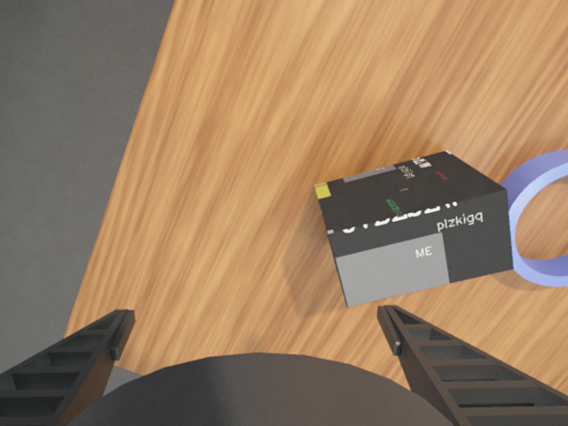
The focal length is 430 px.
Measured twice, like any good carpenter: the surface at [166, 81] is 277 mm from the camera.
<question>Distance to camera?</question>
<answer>277 mm</answer>
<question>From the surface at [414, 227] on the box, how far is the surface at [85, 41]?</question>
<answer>1154 mm</answer>
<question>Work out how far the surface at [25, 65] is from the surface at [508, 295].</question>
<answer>1256 mm</answer>
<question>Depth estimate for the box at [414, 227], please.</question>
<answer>229 mm</answer>
